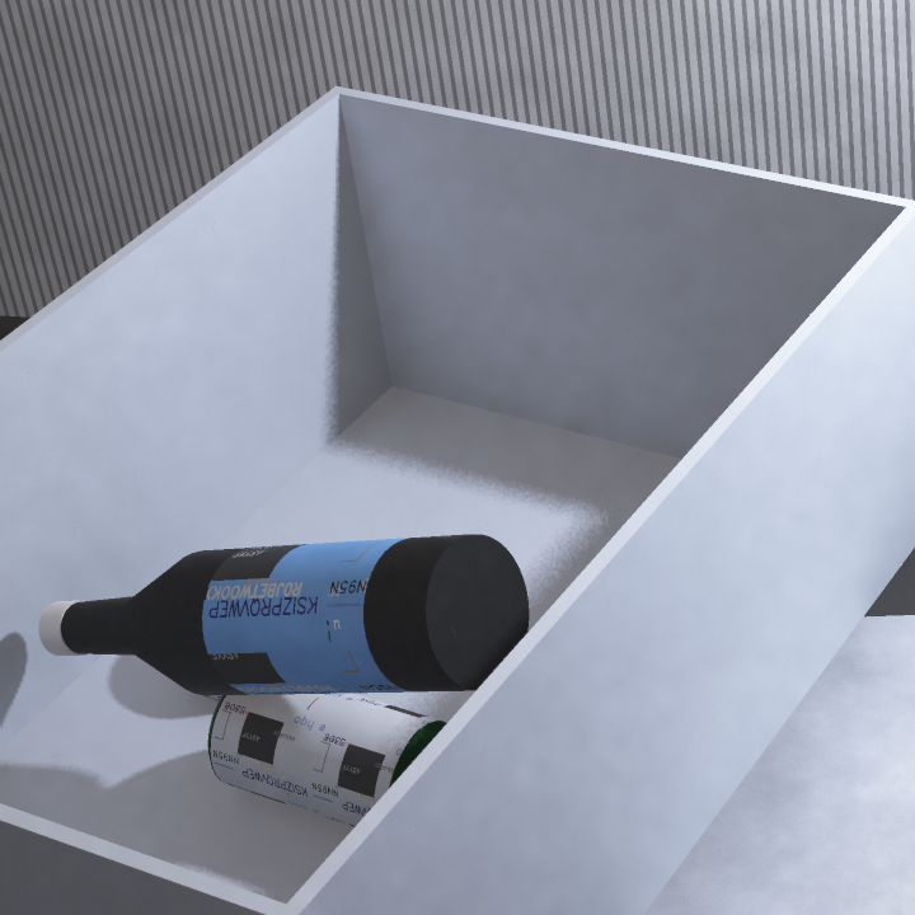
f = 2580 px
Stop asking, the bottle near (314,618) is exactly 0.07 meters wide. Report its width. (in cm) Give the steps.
Actual size ≈ 7.0 cm (your figure)
No estimate is needed, so the answer is 7.0 cm.
